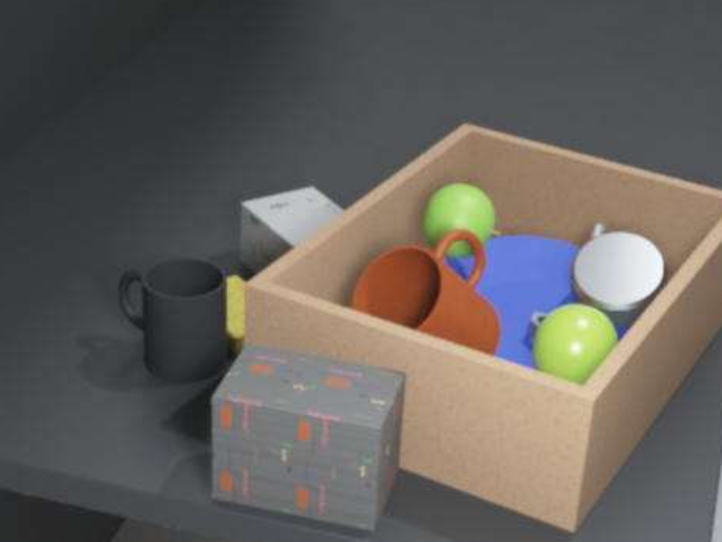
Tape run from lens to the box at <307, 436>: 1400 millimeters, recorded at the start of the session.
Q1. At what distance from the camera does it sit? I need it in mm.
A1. It's 1400 millimeters.

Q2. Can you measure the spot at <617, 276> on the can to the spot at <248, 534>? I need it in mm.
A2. 527 millimeters

